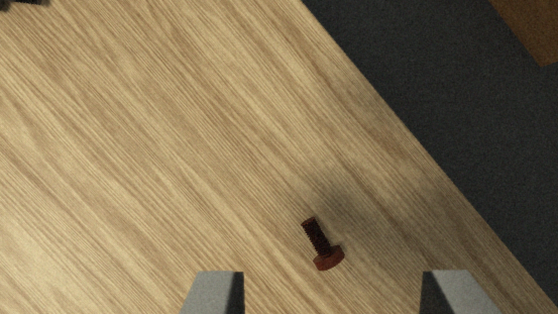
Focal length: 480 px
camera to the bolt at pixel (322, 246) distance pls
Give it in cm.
About 34 centimetres

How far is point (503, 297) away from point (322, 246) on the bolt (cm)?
About 16.8 centimetres

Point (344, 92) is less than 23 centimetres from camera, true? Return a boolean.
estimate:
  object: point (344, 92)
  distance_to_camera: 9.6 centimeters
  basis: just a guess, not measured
False

